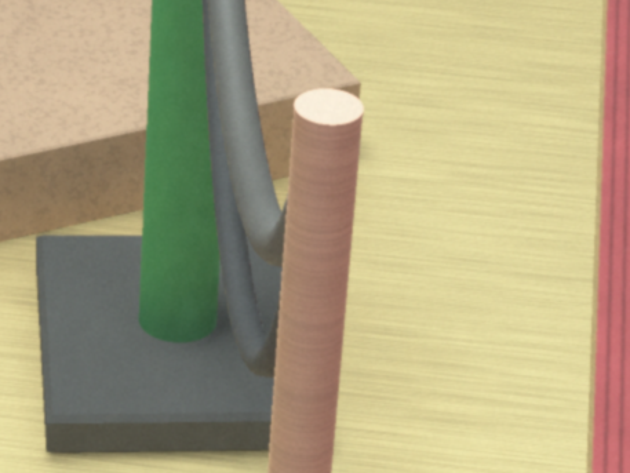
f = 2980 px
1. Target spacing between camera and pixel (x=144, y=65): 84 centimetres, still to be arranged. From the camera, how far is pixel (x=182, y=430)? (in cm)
92.5
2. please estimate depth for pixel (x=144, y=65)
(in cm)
106.2
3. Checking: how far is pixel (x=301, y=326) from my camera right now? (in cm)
61.6
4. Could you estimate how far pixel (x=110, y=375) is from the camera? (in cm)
93.8
